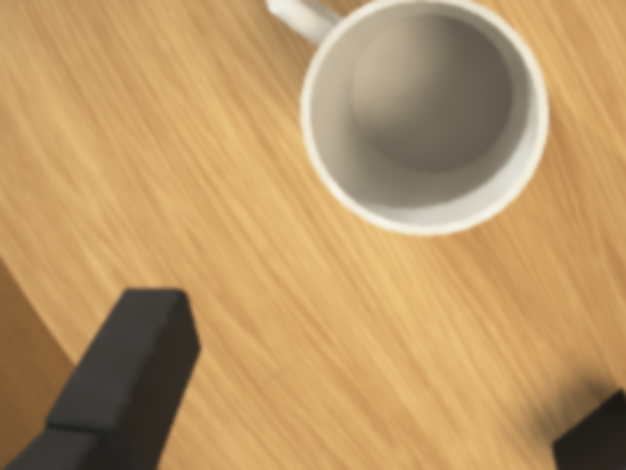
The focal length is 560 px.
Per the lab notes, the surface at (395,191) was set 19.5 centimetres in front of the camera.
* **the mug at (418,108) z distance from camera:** 22.1 centimetres
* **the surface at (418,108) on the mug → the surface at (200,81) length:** 9.8 centimetres
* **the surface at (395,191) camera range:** 19.5 centimetres
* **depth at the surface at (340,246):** 25.4 centimetres
